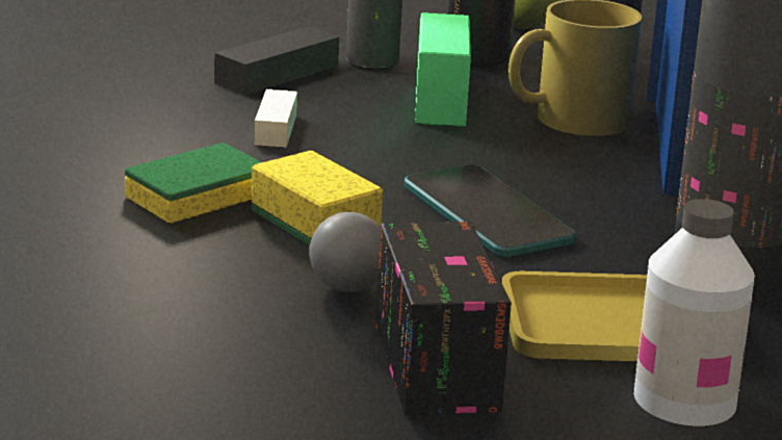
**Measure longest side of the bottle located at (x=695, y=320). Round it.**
I'd put the bottle located at (x=695, y=320) at 14 cm.

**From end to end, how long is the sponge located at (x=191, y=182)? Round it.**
Roughly 10 cm.

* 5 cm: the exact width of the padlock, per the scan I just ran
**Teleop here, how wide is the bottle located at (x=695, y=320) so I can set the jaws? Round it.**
6 cm or so.

